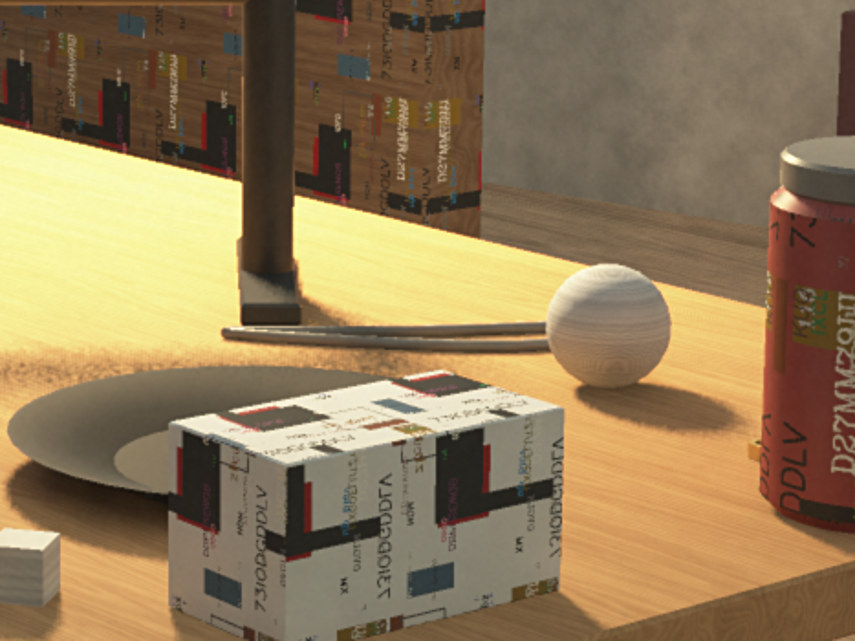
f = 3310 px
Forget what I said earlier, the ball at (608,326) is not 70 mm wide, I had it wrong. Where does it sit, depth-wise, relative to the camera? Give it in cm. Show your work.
Actual size ≈ 5.5 cm
Edge pixels: (565, 282), (652, 369)
Size in the image = √((652 - 565)² + (369 - 282)²) = 123 px
Depth = focal length × actual size / size in the image = 3310 × 5.5 / 123 = 148.0 cm
